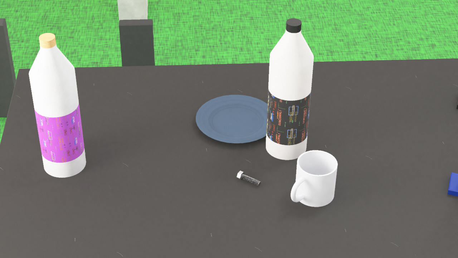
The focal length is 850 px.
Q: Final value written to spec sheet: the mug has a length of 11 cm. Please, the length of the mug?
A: It's 11 cm long.
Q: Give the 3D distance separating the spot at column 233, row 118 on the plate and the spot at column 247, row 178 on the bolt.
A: Straight line: 21 cm.
